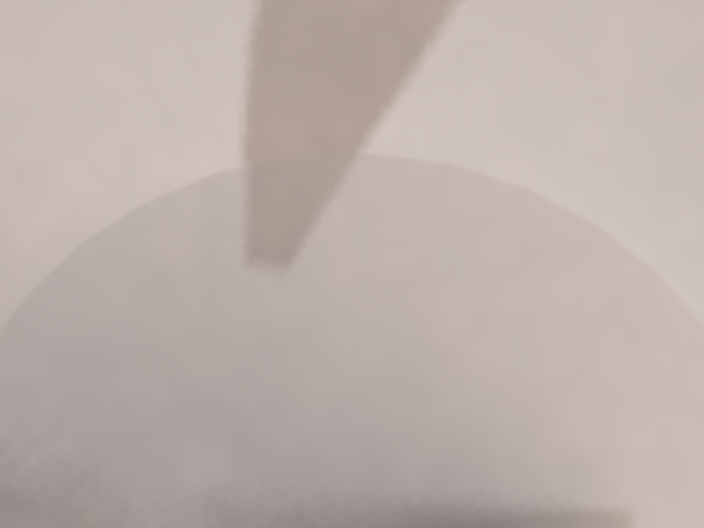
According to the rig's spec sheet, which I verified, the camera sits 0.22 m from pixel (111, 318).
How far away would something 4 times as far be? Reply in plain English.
It works out to 0.88 m.
